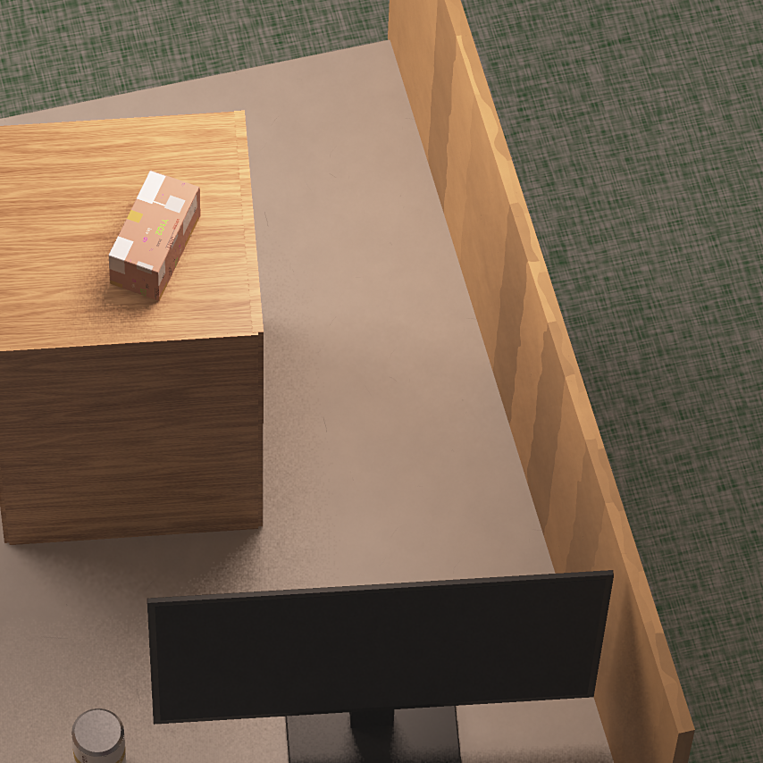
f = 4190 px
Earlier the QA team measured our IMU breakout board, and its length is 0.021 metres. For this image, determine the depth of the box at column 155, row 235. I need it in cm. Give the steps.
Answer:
Physical span ~ 8.0 cm
Edges: (125, 221), (183, 249)
Span in the image = sqrt((183 - 125)**2 + (249 - 221)**2) = 64 px
Distance from the camera = focal length * physical span / span in the image = 4190 * 8.0 / 64 = 523.8 cm
